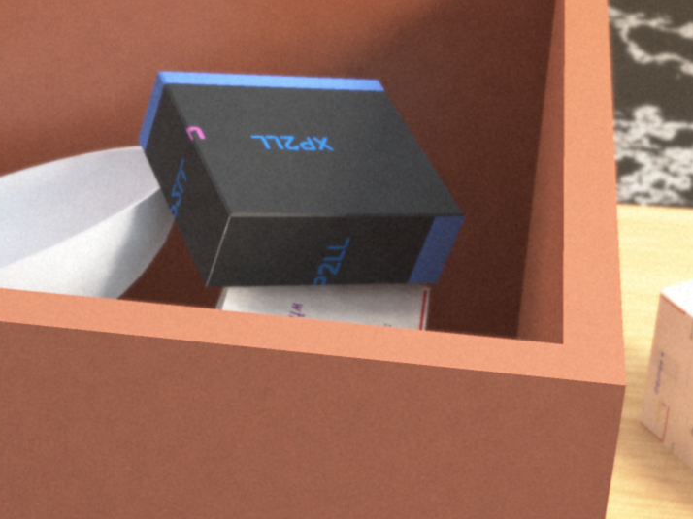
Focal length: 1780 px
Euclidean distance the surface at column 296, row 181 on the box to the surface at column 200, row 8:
132 mm
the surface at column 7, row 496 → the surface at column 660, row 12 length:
2554 mm
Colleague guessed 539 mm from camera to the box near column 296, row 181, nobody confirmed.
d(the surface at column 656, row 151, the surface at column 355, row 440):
2092 mm
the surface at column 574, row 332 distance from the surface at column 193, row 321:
84 mm
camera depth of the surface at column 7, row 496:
411 mm
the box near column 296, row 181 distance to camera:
550 mm
